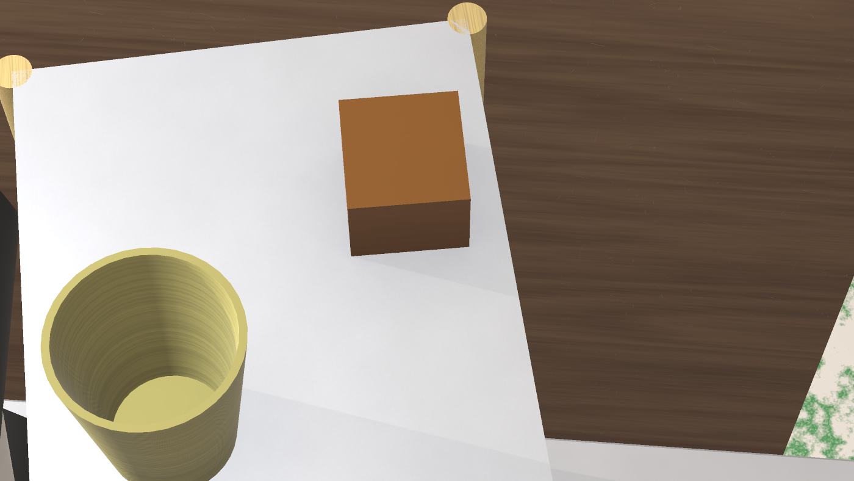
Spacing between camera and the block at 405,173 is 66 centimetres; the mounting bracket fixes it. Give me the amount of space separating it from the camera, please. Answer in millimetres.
660 millimetres

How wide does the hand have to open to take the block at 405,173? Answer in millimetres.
Approximately 41 millimetres

